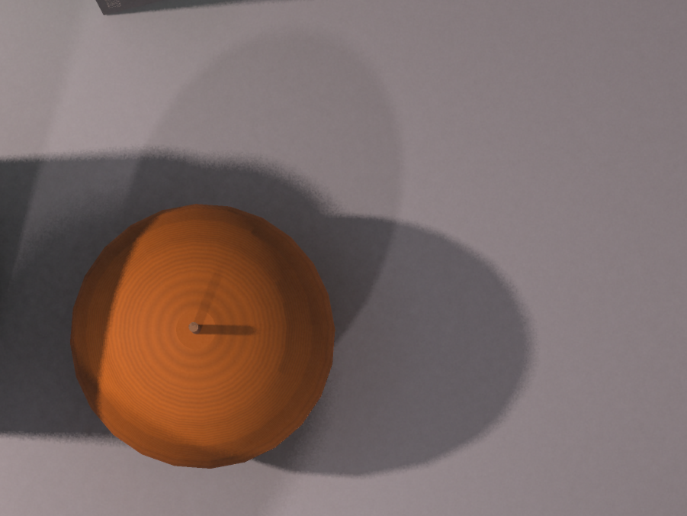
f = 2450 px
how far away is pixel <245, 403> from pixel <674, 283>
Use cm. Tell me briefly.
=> Approximately 13.9 centimeters.
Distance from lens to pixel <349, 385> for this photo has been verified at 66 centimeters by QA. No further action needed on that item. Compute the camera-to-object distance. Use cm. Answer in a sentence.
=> It's 66 centimeters away.
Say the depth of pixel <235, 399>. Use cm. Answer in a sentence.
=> That's 60.2 centimeters.
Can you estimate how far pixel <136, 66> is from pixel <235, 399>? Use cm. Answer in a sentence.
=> It comes to 11.3 centimeters.
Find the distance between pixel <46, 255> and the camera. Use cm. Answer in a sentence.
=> The camera is 66.3 centimeters from pixel <46, 255>.
